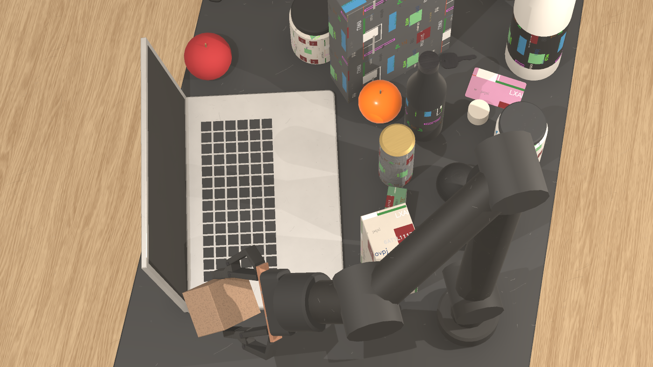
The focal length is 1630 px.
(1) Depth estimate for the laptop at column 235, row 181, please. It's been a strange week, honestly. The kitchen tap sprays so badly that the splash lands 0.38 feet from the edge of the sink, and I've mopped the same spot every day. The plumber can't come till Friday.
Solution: around 8.3 feet
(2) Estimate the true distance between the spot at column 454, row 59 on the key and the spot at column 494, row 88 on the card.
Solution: around 0.3 feet
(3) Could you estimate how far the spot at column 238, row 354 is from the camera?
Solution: around 8 feet
